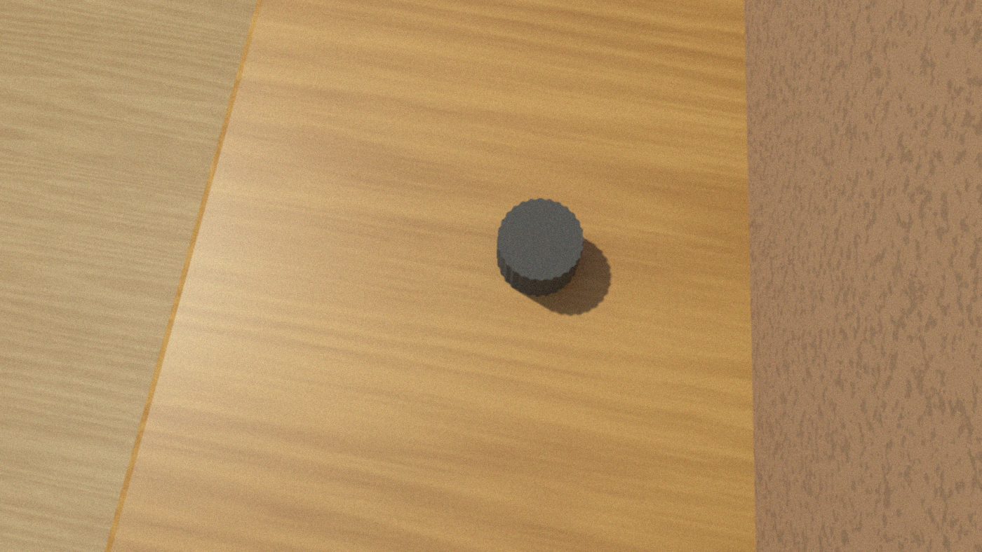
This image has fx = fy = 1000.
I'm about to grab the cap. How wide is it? I'd put it at 17 mm.
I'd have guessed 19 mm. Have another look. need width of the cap I'd estimate 17 mm.
